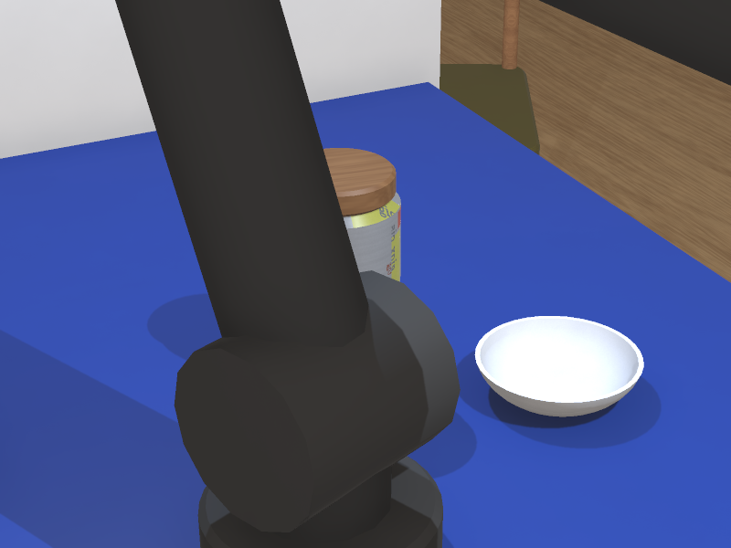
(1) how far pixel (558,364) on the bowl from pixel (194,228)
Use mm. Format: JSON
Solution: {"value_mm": 321}
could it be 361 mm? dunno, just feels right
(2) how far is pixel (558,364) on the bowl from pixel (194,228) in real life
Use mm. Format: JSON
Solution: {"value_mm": 321}
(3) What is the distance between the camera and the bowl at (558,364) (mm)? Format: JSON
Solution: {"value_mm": 911}
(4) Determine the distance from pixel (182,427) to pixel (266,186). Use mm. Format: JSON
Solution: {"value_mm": 134}
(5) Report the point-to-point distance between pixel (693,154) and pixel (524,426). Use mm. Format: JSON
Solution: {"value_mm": 2743}
